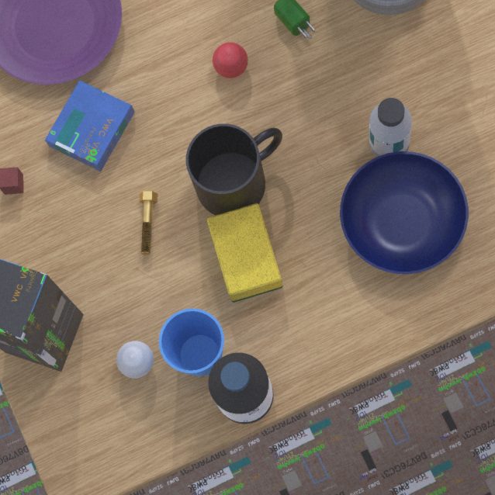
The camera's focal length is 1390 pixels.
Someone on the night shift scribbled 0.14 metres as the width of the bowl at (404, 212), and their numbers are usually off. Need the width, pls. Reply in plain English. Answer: 0.15 metres or so.
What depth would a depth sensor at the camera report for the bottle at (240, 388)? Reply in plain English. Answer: The depth is 1.46 metres.
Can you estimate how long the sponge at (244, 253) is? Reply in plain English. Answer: Looks like 0.1 metres.
